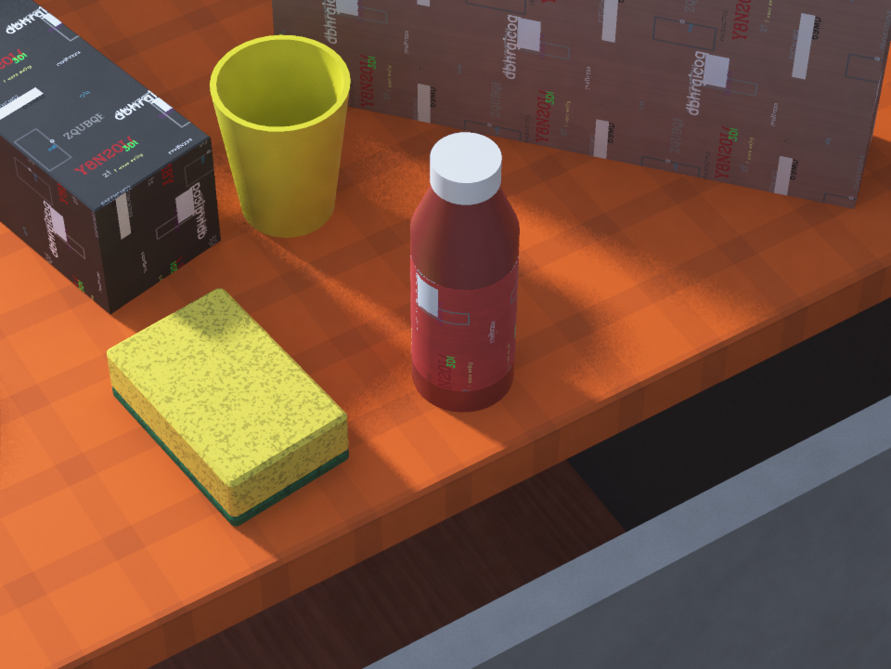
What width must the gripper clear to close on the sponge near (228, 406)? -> 6.9 centimetres
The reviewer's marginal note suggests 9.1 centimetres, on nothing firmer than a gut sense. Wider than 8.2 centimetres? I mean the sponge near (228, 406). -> no
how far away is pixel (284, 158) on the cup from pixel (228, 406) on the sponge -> 12.9 centimetres
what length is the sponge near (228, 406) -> 10.2 centimetres
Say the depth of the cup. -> 111.9 centimetres
